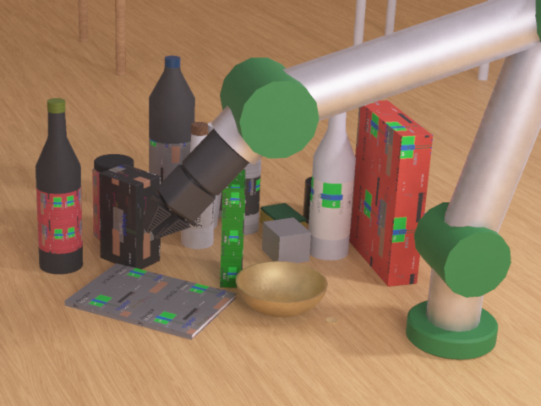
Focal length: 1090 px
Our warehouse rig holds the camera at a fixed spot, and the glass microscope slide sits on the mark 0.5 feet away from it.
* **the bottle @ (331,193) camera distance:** 6.4 feet.
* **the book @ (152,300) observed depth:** 5.9 feet.
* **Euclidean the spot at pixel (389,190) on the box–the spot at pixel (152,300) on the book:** 1.4 feet.
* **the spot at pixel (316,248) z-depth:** 6.5 feet.
